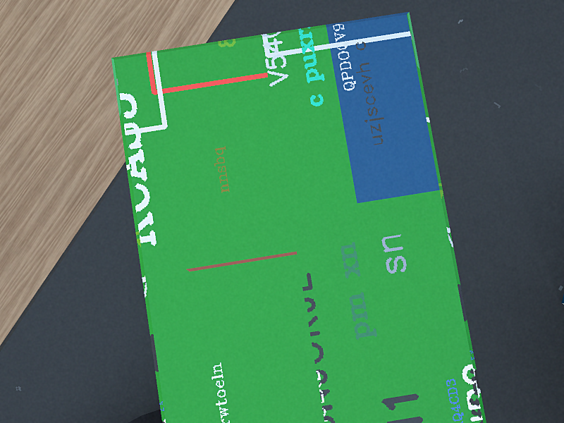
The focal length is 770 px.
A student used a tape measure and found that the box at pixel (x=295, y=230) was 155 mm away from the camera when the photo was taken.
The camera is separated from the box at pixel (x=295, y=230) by 155 mm.
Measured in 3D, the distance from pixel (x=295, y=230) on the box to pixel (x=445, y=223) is 30 mm.
